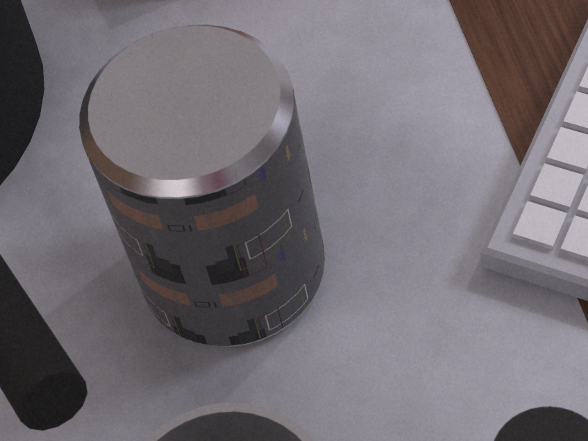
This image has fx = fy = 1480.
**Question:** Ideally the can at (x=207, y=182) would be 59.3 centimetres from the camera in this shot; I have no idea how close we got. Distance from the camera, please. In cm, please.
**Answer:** 48.1 centimetres

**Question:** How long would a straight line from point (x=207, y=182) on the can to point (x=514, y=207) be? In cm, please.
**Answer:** 14.6 centimetres

